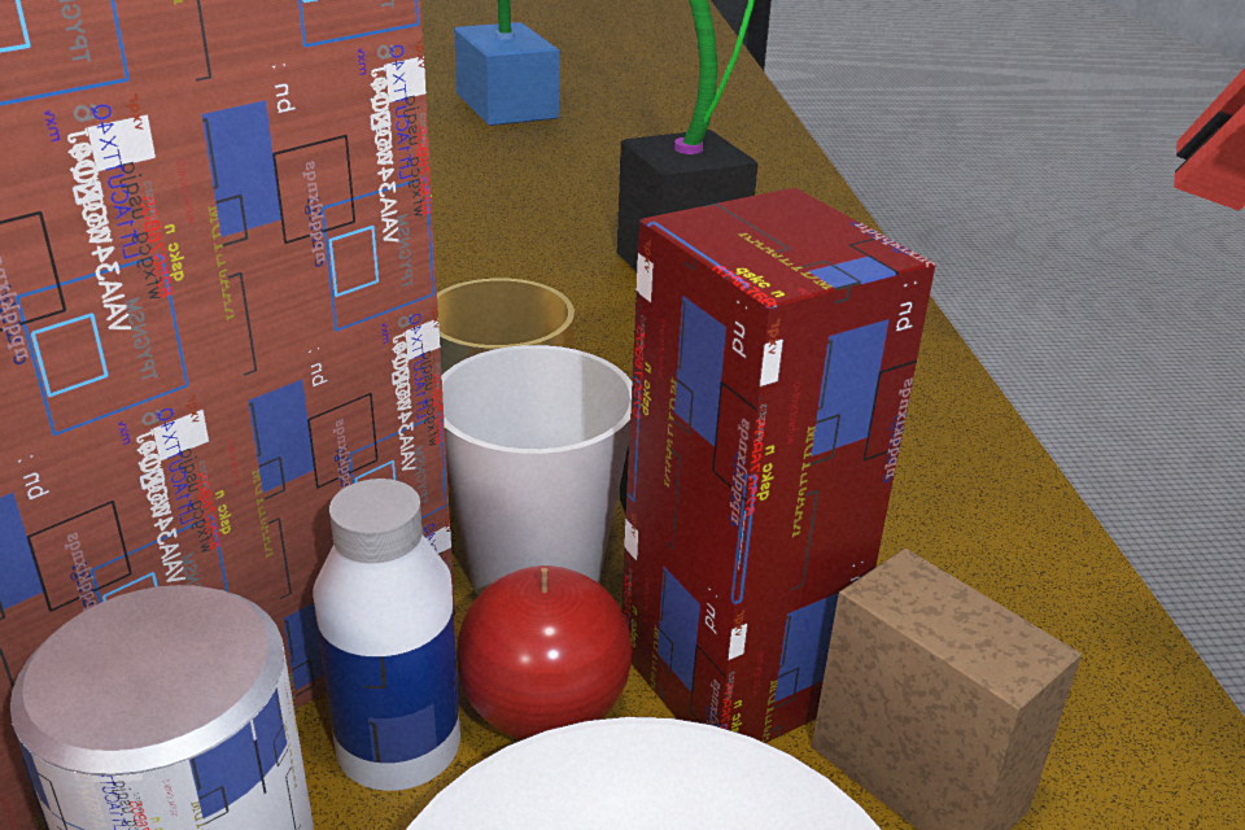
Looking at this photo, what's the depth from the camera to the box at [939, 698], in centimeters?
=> Approximately 39 centimeters
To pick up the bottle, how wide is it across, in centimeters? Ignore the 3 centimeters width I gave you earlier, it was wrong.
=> Approximately 5 centimeters
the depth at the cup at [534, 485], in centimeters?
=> Approximately 46 centimeters
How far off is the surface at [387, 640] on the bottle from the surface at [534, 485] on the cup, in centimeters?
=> Approximately 10 centimeters
